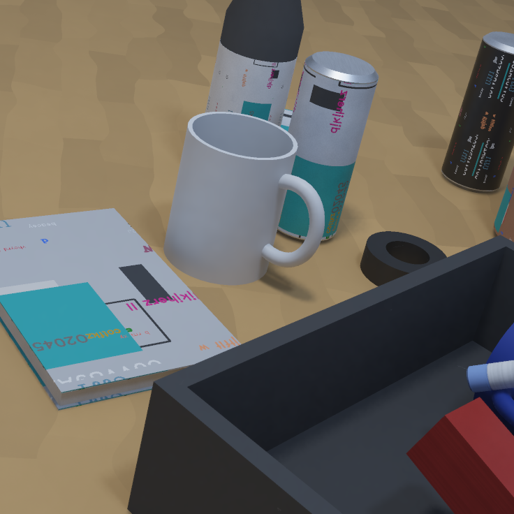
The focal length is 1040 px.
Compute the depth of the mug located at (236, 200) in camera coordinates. 66.8 cm.
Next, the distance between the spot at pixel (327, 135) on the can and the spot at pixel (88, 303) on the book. 21.5 cm.
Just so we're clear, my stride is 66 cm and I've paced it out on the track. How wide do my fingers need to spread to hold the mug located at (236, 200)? 10.1 cm.
